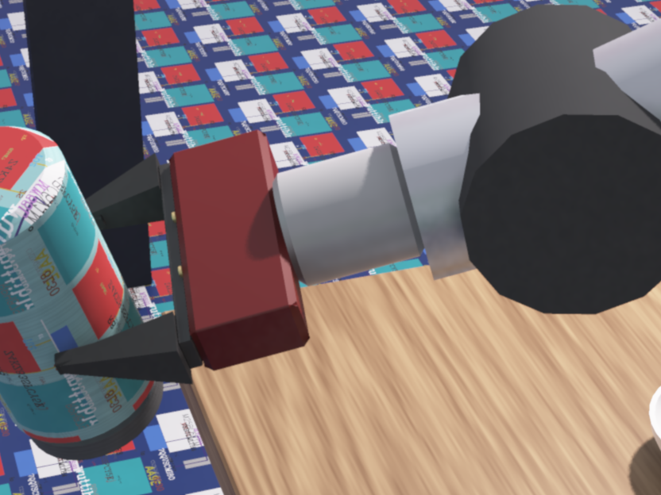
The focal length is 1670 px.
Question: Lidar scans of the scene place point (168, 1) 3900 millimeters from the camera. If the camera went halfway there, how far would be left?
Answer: 1950 millimeters

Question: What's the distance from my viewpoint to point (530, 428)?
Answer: 1207 millimeters

